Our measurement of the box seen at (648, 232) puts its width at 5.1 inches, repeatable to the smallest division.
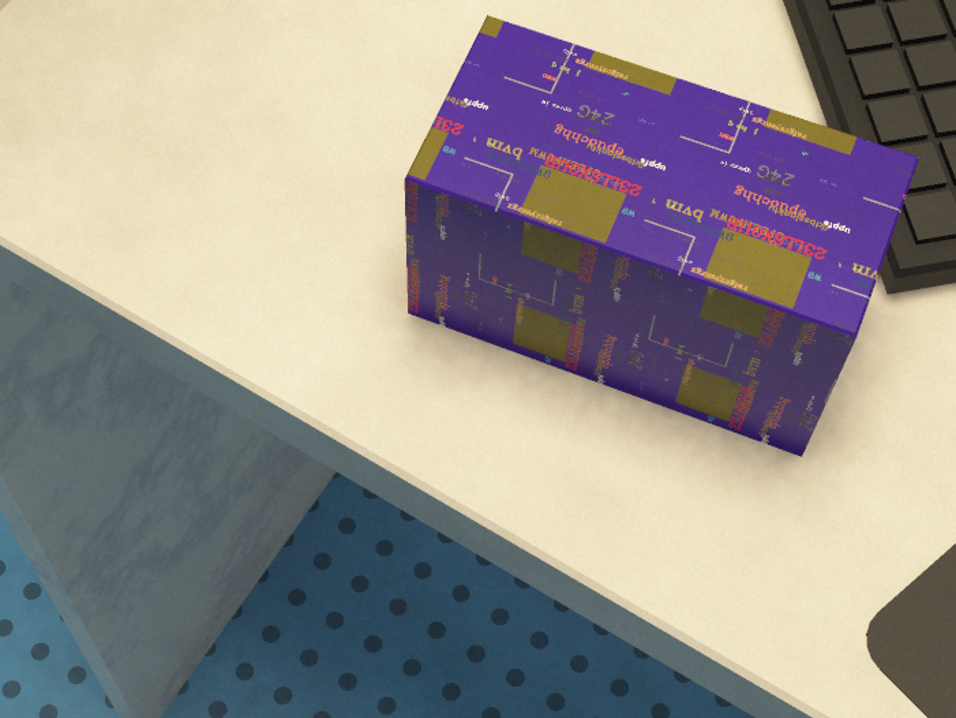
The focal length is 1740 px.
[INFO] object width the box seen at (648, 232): 5.1 inches
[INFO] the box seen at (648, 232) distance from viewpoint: 18.7 inches
